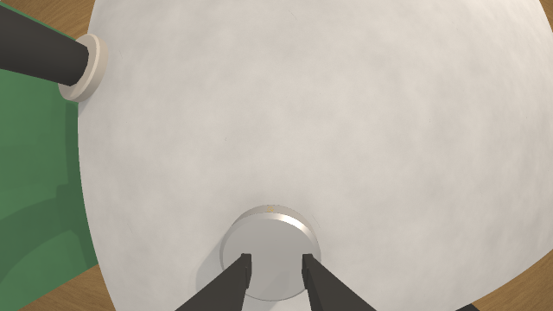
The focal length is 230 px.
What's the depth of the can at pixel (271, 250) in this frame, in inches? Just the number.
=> 6.8
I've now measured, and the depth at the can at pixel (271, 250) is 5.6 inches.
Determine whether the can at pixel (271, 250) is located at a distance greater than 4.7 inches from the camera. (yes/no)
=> Yes
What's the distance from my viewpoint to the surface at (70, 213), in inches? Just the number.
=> 12.8
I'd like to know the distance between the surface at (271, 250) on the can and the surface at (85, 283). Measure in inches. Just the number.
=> 55
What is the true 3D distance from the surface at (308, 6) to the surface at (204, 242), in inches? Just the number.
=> 8.5
